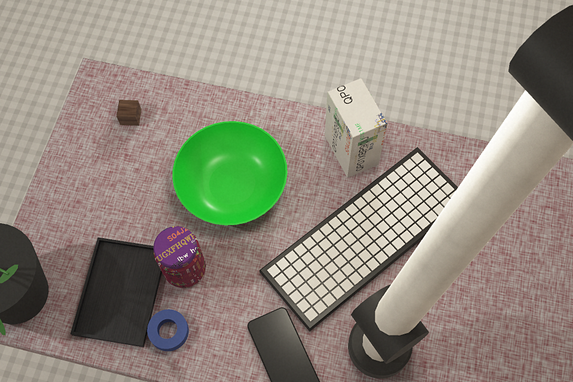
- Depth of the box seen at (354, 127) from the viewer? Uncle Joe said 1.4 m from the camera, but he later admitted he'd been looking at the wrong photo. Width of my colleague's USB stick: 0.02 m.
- 1.195 m.
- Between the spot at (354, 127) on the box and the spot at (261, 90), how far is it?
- 0.954 m.
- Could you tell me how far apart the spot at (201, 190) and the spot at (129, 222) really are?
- 0.135 m.
